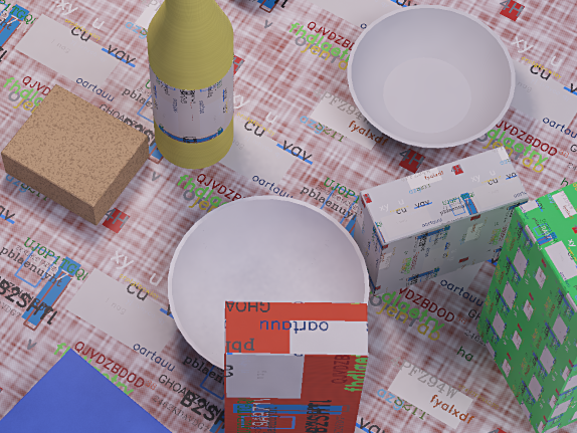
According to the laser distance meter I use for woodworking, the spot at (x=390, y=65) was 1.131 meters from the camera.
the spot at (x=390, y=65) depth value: 1.131 meters
